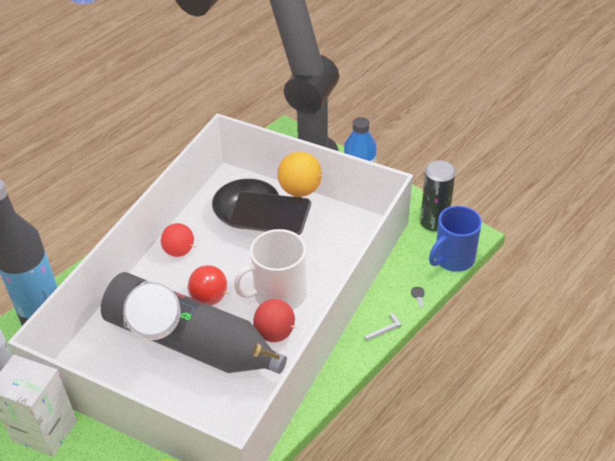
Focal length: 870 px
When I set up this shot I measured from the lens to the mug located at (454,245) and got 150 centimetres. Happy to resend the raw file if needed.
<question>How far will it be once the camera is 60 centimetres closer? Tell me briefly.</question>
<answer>That would be 90 centimetres.</answer>
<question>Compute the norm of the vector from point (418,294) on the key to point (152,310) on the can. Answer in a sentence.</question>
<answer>Point (418,294) on the key and point (152,310) on the can are 46.1 centimetres apart.</answer>
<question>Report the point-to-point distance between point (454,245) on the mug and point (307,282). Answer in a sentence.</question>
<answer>Going straight from point (454,245) on the mug to point (307,282) covers 26.2 centimetres.</answer>
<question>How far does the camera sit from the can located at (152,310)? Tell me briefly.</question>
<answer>The can located at (152,310) sits 133.9 centimetres from the camera.</answer>
